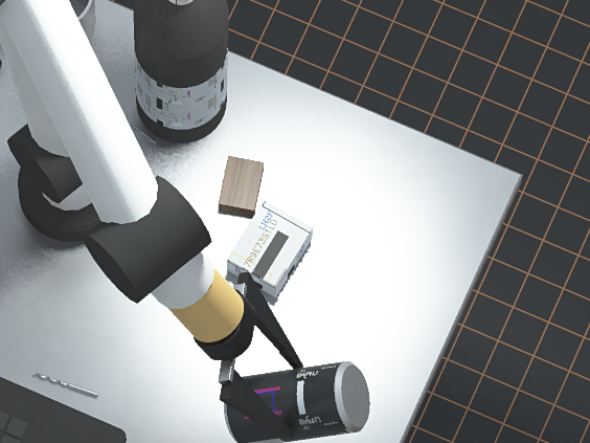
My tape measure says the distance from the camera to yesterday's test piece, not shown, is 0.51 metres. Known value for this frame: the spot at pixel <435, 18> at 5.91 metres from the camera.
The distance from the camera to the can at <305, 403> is 4.82 metres.
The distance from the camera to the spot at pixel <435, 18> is 5.91 metres.
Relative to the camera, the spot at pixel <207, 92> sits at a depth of 4.96 metres.
